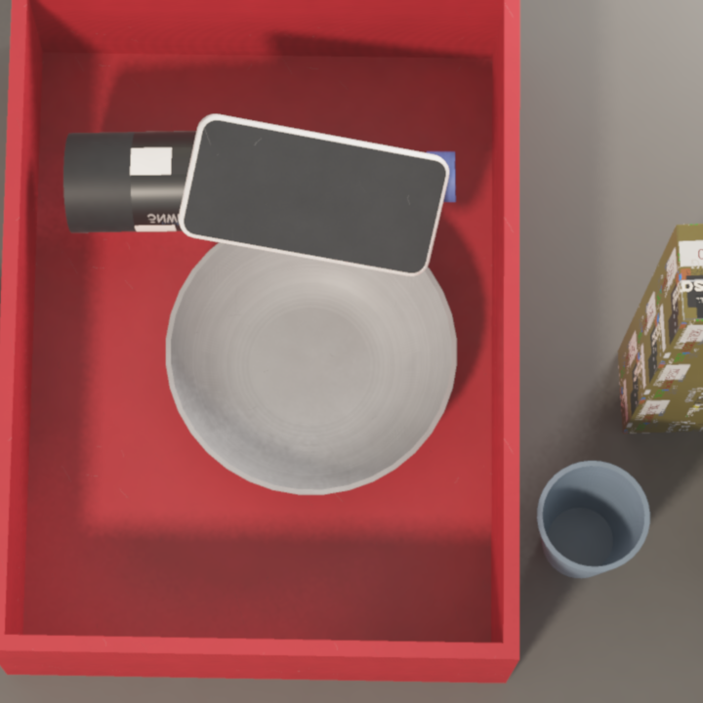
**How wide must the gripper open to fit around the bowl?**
Width-wise, the bowl comes in at 0.17 meters.

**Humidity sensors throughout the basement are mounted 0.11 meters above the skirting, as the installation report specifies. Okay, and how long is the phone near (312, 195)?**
The span of the phone near (312, 195) along its longest direction is 0.15 meters.

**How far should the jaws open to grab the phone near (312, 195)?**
Edge to edge, the phone near (312, 195) spans 0.07 meters.

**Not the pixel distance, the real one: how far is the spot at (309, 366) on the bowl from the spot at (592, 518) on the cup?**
A straight line from the spot at (309, 366) on the bowl to the spot at (592, 518) on the cup would be 0.2 meters long.

